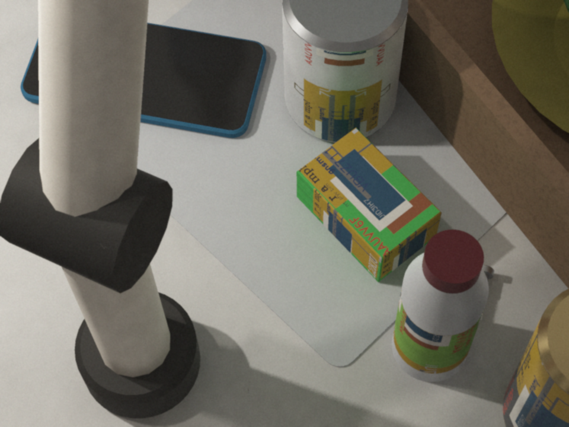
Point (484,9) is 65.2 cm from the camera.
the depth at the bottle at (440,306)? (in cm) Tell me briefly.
In camera coordinates, the bottle at (440,306) has a depth of 48.6 cm.

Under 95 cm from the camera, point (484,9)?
yep

